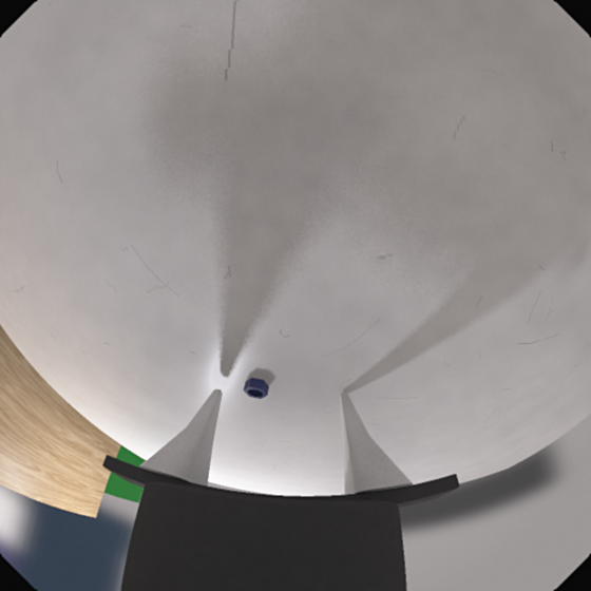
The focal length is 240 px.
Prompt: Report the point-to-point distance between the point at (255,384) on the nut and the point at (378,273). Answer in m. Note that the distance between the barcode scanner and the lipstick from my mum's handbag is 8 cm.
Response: 0.069

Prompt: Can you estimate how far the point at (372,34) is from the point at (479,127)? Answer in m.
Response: 0.032

